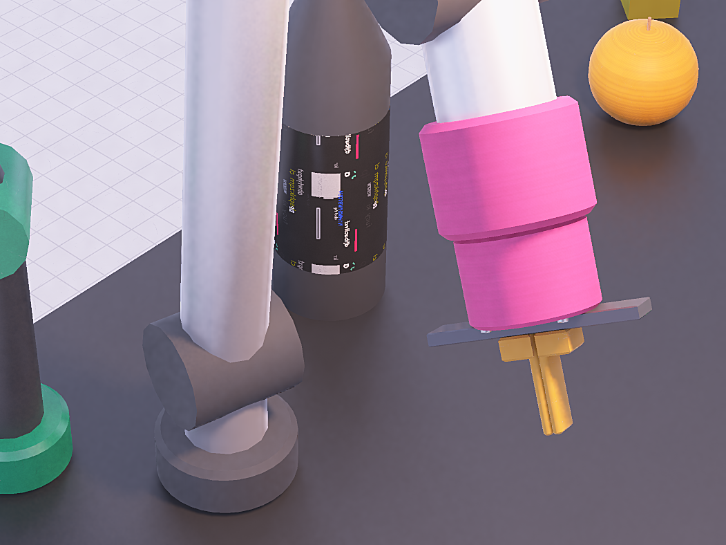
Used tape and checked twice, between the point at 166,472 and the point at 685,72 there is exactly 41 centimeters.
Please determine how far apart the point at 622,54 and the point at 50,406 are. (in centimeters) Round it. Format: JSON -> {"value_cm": 41}
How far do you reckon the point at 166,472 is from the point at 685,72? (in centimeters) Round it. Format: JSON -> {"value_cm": 41}
